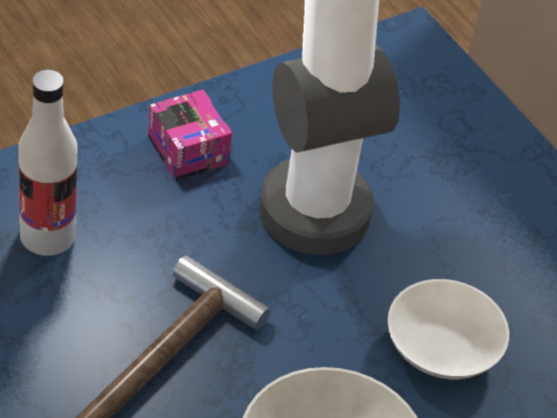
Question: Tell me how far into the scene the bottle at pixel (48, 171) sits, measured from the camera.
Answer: Approx. 1.68 m

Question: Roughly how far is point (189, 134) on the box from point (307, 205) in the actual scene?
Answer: Approx. 0.16 m

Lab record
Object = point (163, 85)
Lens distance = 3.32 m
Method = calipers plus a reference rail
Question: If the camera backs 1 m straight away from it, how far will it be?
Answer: 4.32 m

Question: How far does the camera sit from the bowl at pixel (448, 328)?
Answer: Approx. 1.76 m

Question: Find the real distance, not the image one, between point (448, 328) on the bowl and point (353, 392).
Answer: Approx. 0.16 m

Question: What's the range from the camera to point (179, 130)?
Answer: Approx. 1.85 m

